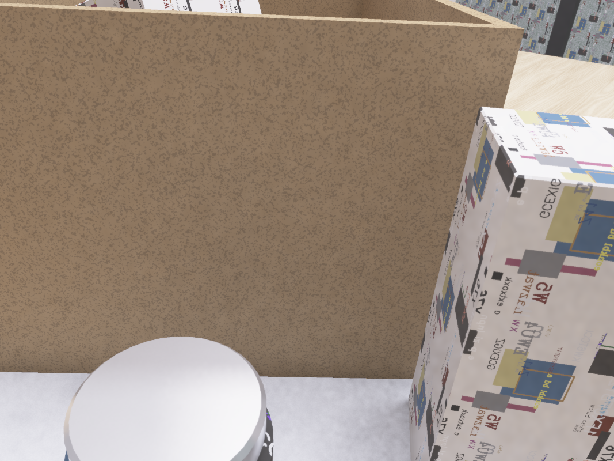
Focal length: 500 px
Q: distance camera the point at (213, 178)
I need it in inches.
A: 9.9 in
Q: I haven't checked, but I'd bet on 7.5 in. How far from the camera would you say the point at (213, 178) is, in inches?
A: 9.9 in
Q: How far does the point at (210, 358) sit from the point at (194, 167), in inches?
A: 4 in
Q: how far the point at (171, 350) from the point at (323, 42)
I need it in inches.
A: 5.8 in
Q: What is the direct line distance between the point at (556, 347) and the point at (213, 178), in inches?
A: 6.7 in
